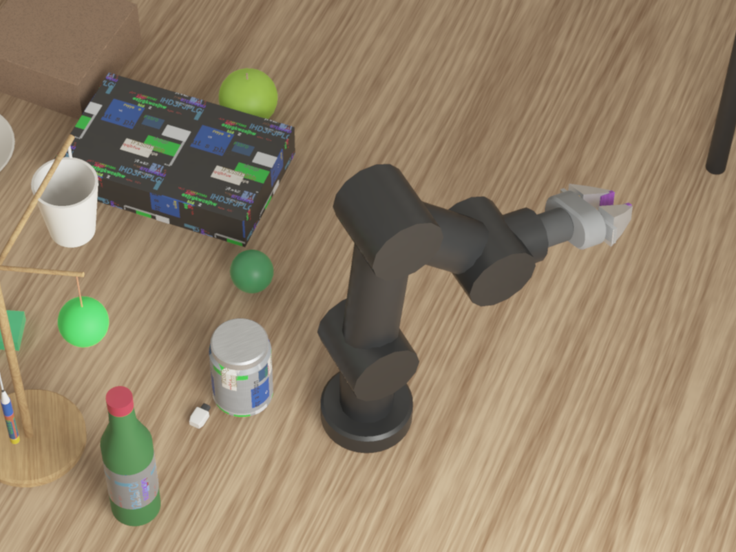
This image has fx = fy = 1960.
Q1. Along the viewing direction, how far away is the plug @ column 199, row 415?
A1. 2.42 m

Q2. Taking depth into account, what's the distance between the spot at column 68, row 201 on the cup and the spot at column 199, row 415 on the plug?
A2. 0.34 m

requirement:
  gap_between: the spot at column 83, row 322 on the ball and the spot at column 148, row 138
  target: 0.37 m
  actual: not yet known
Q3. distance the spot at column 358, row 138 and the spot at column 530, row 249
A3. 0.52 m

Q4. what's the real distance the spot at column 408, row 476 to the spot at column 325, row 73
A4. 0.68 m

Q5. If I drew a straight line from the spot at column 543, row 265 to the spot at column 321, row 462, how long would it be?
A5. 0.42 m

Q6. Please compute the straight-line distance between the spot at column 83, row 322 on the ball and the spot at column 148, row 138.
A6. 0.54 m

